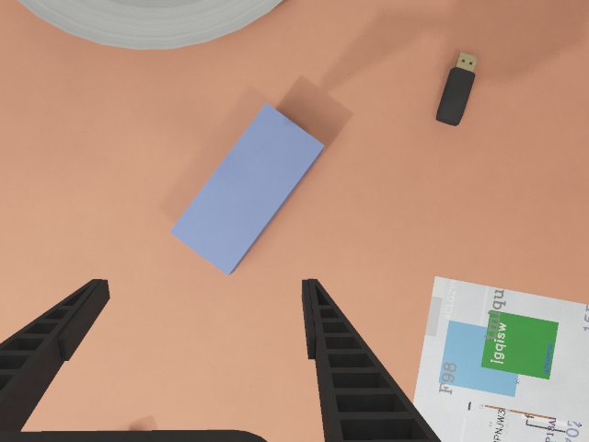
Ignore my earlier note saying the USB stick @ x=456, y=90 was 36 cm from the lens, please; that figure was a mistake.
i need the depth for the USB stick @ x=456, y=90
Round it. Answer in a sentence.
It's about 30 cm away.
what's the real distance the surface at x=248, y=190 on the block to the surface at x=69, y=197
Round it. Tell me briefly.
Approximately 13 cm.
